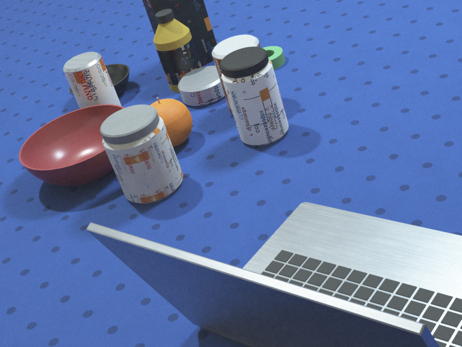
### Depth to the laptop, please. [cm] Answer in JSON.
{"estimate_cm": 81.3}

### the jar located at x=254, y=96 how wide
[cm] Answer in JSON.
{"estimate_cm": 7.2}

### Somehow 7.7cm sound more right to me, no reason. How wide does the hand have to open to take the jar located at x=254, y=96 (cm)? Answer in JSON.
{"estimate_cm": 7.2}

